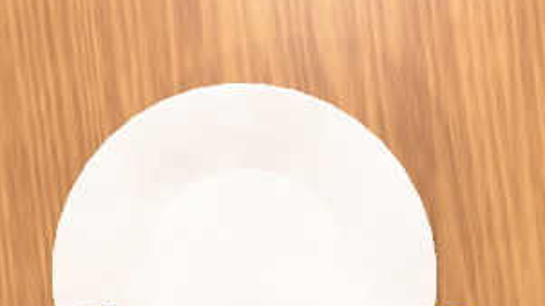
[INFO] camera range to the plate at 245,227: 0.27 meters.
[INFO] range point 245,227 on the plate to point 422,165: 0.09 meters.
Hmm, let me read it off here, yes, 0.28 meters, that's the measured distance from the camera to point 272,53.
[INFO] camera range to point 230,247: 0.27 meters.
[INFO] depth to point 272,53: 0.28 meters.
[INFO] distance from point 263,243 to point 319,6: 0.12 meters.
